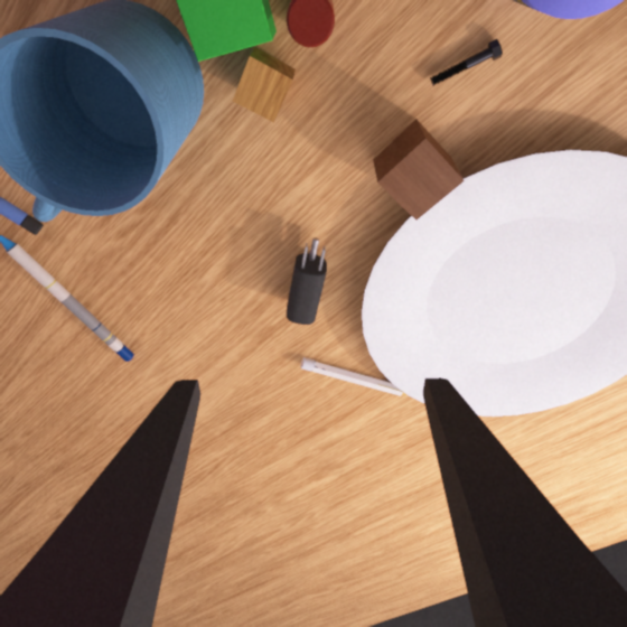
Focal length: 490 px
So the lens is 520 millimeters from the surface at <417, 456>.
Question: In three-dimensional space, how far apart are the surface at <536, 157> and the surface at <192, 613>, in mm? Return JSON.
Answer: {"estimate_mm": 827}

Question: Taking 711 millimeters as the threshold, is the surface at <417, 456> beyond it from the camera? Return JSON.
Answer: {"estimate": false}

